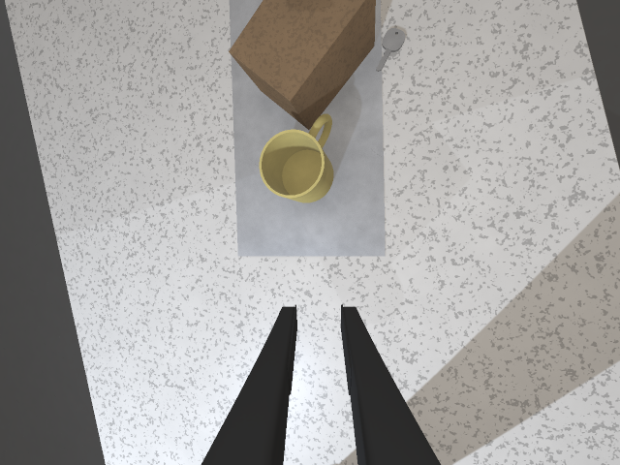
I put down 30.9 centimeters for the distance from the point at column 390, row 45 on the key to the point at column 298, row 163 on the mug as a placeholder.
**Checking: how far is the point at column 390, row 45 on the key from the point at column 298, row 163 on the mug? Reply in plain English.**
Looks like 19.3 centimeters.

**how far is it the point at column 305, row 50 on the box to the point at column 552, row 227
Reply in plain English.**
Roughly 35.2 centimeters.

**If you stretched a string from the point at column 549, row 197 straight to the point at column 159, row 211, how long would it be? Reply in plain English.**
Straight line: 55 centimeters.

